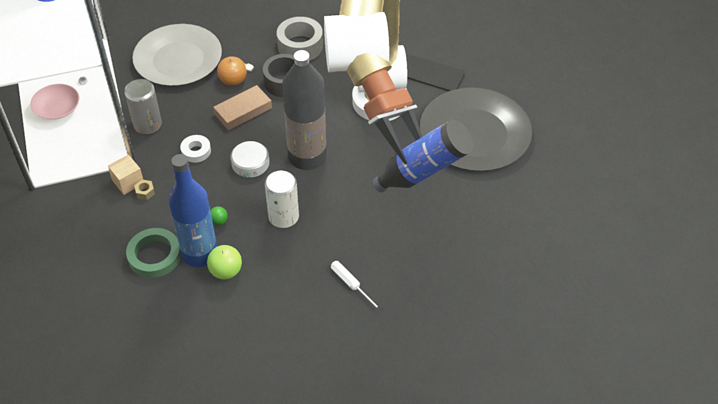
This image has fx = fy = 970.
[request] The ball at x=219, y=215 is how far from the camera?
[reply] It's roughly 2.07 meters from the lens.
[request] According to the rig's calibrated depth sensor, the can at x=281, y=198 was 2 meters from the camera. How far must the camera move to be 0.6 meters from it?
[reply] It works out to 1.4 meters.
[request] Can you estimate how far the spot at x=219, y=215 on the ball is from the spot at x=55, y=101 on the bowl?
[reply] I get 0.56 meters.
